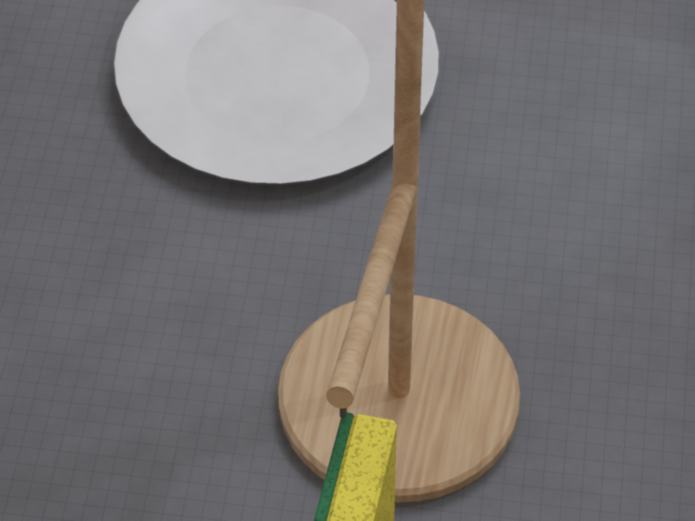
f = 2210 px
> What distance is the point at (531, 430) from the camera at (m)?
around 1.37 m
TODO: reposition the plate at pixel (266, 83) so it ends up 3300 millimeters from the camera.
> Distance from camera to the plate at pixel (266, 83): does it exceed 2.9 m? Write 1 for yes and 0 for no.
0
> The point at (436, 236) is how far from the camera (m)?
around 1.47 m
